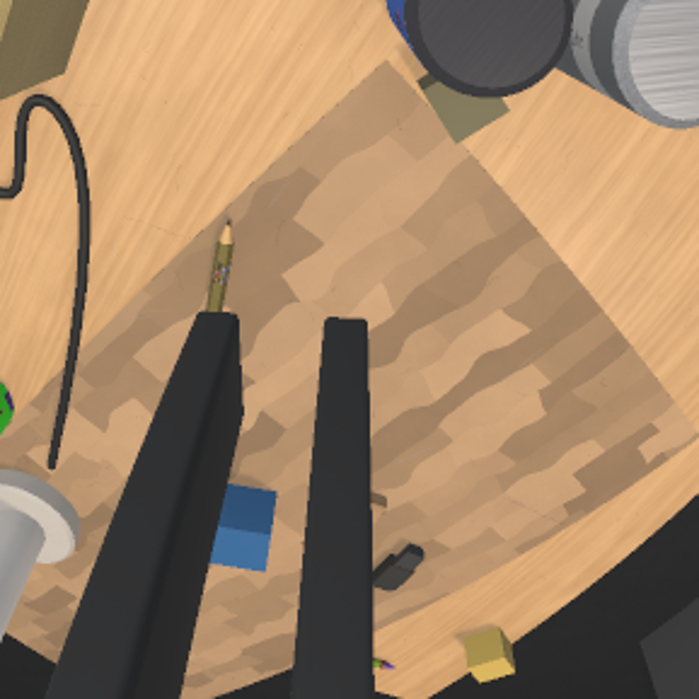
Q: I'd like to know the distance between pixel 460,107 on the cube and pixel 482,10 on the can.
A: 0.115 m
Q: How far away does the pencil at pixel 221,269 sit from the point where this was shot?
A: 0.356 m
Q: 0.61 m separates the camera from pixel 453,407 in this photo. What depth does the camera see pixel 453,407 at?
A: 0.61 m
